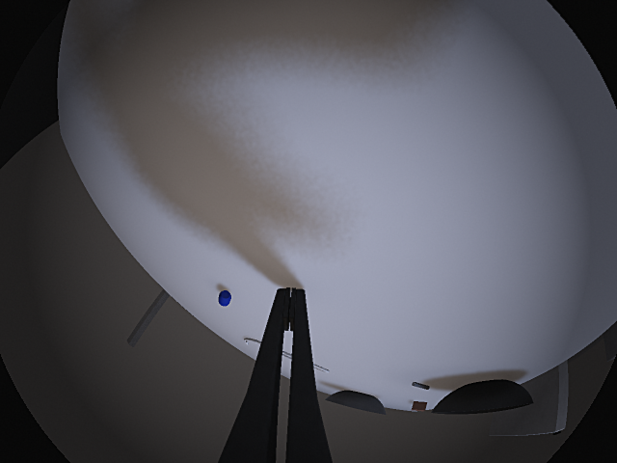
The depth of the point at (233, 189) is 7 cm.
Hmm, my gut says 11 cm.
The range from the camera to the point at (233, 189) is 7 cm.
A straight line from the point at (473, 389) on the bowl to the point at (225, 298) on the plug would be 25 cm long.
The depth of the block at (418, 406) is 30 cm.
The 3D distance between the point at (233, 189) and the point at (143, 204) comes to 10 cm.
